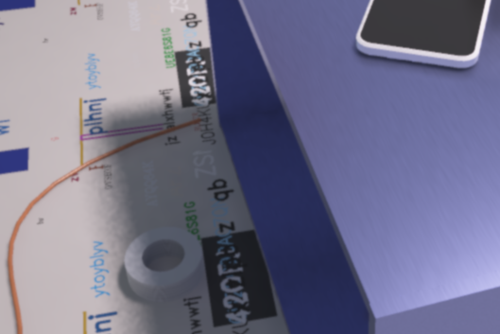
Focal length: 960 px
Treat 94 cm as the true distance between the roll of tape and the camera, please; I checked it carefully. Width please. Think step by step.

Depth = 94.0 cm (given)
Edge pixels: (127, 271), (201, 257)
Apparent size = √((201 − 127)² + (271 − 257)²) = 75 px
Actual size = depth × apparent size ÷ focal length = 94.0 × 75 ÷ 960 = 7.3 cm
